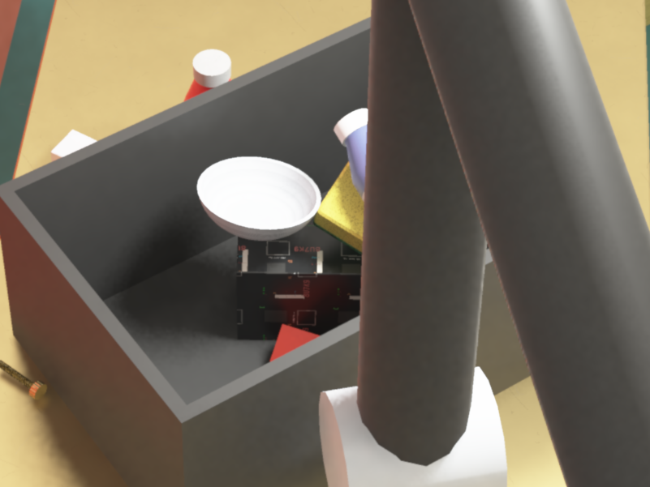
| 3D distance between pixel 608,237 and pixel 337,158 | 81 centimeters |
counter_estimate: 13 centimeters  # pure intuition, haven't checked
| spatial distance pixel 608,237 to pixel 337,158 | 81 centimeters |
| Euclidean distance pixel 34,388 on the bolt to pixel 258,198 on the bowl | 22.6 centimeters |
